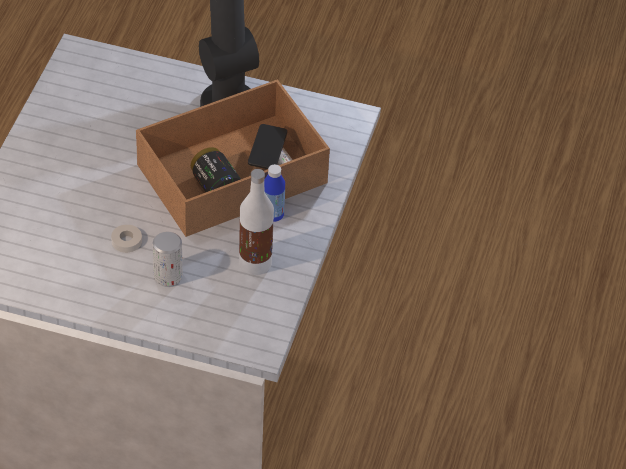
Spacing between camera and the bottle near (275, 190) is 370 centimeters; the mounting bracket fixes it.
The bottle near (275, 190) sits 370 centimeters from the camera.
